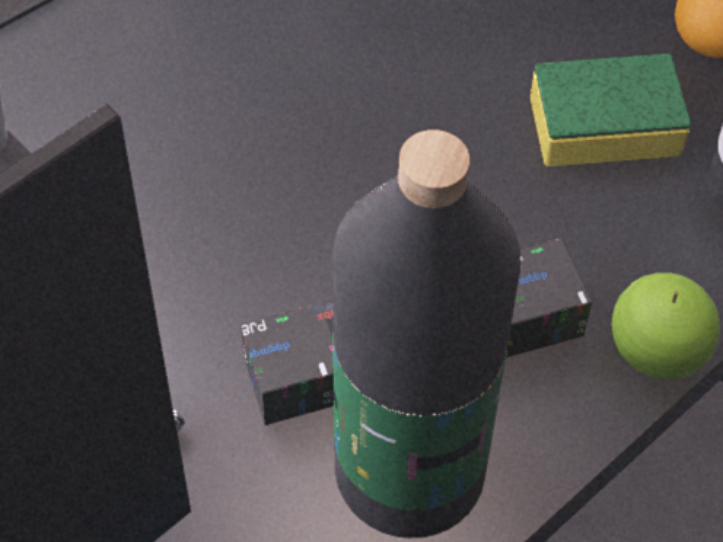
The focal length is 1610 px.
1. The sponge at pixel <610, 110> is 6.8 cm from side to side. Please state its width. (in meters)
0.068 m
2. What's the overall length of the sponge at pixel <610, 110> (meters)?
0.098 m
